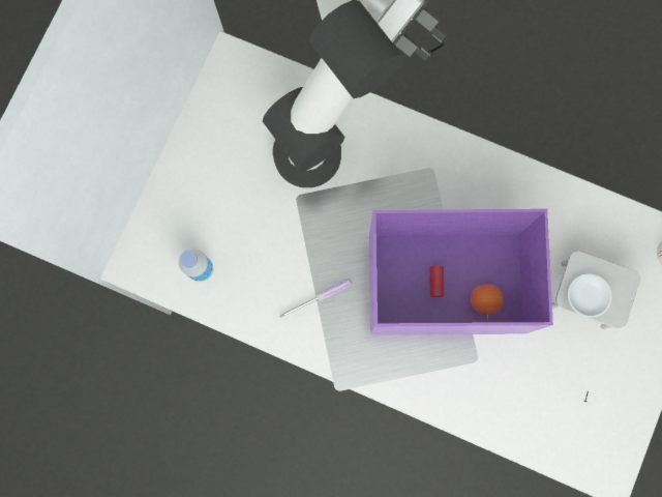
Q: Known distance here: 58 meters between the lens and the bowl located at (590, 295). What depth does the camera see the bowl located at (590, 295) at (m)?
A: That 58 meters doesn't fit this picture. I'd estimate 1.54 meters.
